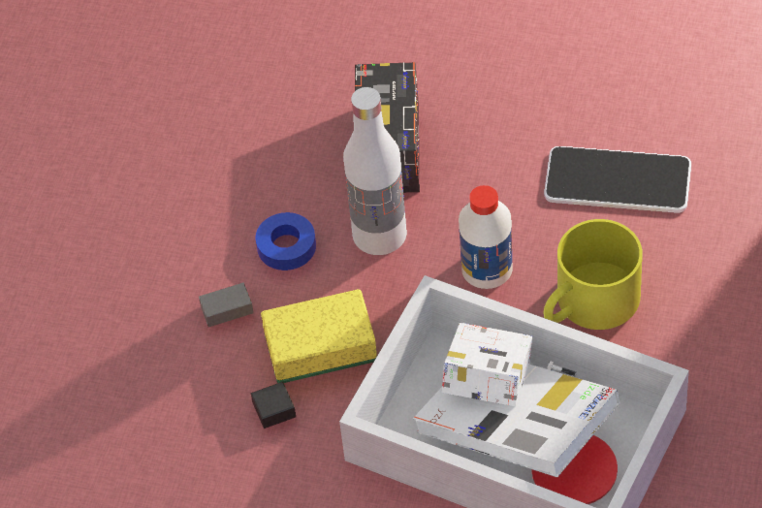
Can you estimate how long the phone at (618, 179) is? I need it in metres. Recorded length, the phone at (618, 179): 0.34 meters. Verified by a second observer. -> 0.34 meters.
